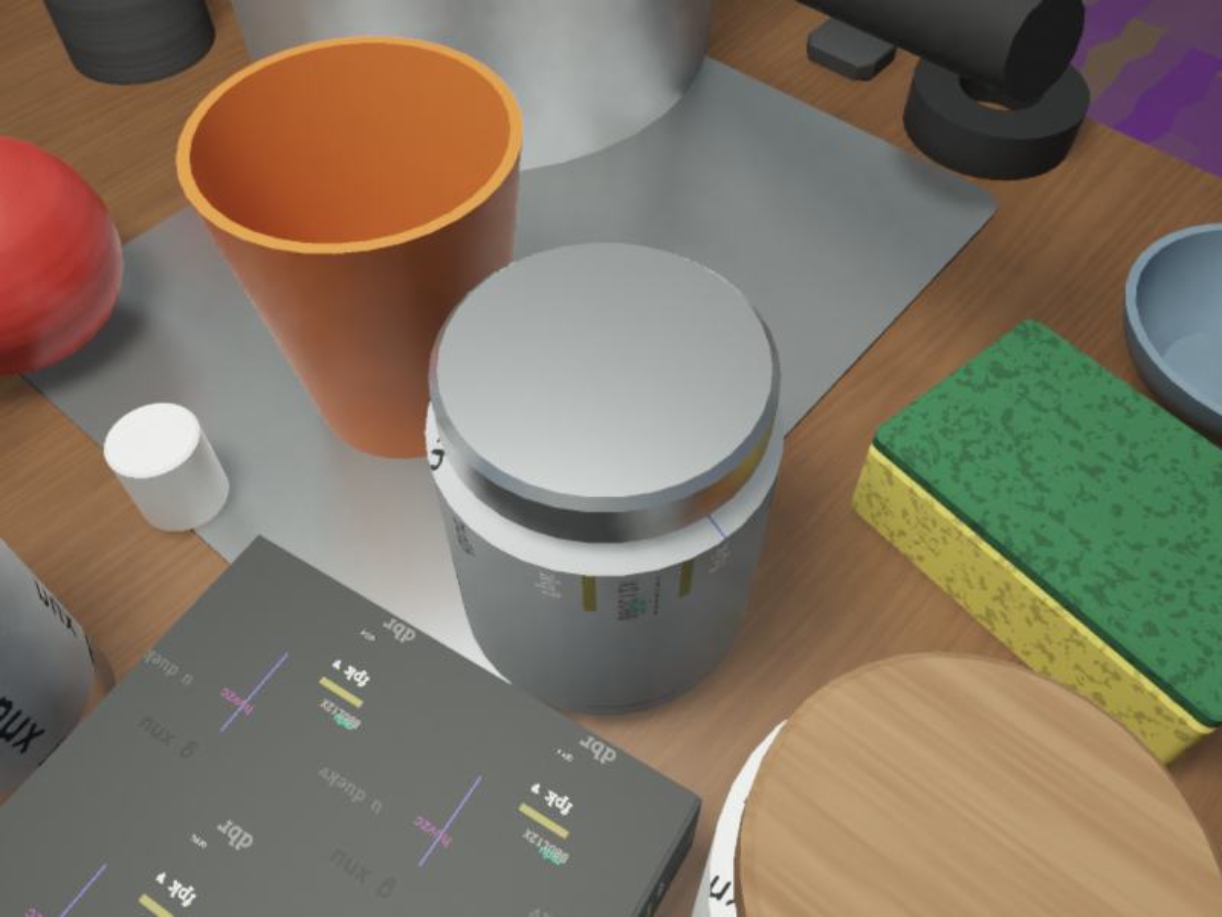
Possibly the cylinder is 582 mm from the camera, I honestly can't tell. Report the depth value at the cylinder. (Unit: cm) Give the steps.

Real size: about 3.6 cm
Opposite edges: (132, 411), (205, 520)
Size in pixels = sqrt((205 - 132)^2 + (520 - 411)^2) = 131 px
Focal length: about 1040 px
Distance from the camera = focal length * real size / size in pixels = 1040 * 3.6 / 131 = 28.6 cm
